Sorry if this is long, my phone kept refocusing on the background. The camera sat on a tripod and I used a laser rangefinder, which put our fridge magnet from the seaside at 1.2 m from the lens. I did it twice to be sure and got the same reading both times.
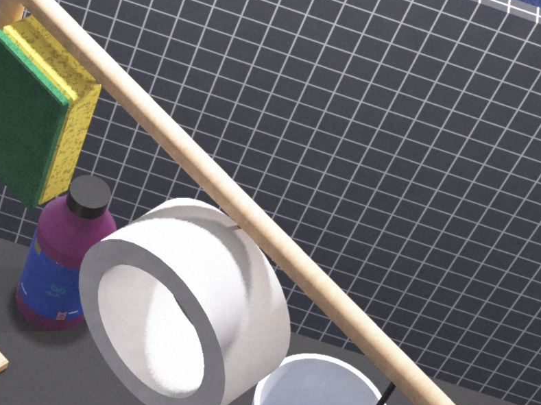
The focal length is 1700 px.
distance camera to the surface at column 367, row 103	1.545 m
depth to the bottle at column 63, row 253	1.221 m
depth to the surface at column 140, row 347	0.896 m
